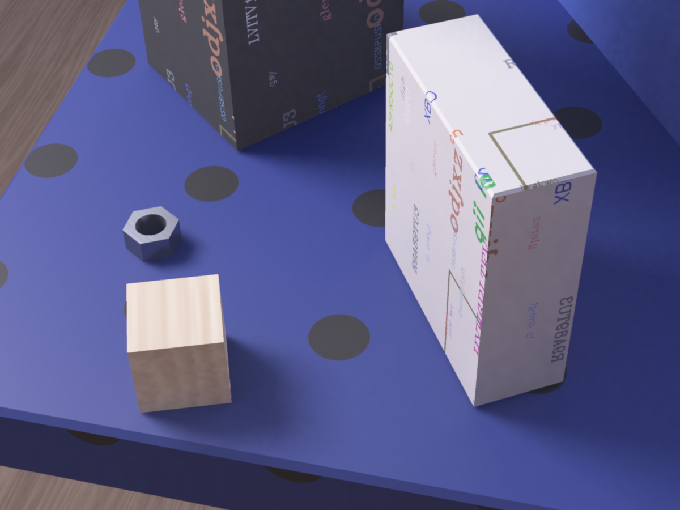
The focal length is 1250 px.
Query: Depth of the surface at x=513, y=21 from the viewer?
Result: Approximately 50 cm.
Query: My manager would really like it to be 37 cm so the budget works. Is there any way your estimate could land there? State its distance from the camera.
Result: Approximately 50 cm.
